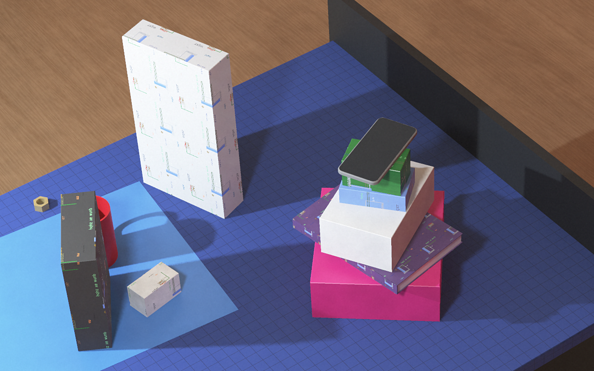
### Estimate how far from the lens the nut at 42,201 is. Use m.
3.11 meters.

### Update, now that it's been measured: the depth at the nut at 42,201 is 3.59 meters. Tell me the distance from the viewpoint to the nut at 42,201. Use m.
3.59 meters.

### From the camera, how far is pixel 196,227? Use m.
3.52 meters.

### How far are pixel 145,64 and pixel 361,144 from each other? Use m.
0.48 meters.

